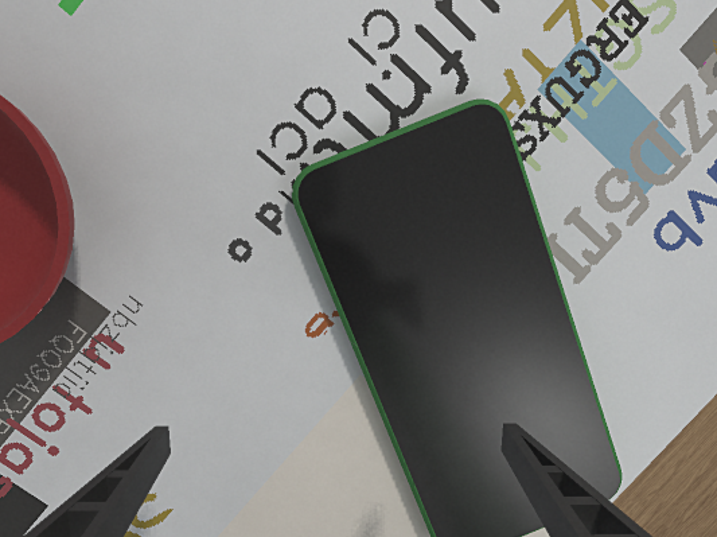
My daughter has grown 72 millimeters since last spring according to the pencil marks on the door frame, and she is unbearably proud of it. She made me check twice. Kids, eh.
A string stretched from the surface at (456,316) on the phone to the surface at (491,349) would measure 18 millimeters.
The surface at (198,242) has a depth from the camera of 157 millimeters.
